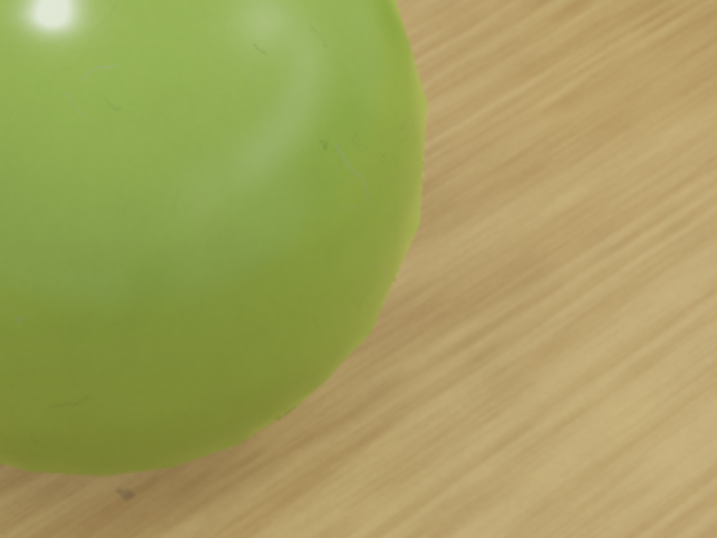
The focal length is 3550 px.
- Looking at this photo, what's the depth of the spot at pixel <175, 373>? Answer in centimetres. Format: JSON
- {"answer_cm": 40.5}
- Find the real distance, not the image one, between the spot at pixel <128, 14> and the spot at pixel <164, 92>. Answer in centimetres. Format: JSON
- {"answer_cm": 1}
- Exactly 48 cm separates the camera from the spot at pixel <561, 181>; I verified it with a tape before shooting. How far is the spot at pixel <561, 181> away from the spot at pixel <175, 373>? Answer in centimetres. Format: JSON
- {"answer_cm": 9.5}
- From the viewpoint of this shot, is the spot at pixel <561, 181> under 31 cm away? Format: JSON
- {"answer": false}
